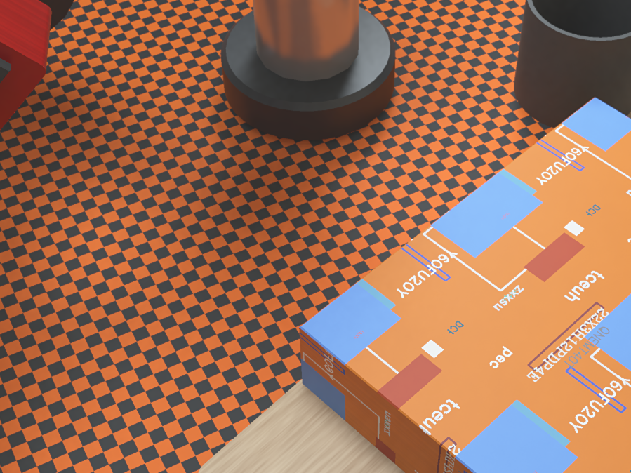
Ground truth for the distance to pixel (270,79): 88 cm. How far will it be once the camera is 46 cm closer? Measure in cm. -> 42
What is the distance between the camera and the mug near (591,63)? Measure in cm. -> 83.9
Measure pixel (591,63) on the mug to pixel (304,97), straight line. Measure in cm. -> 21
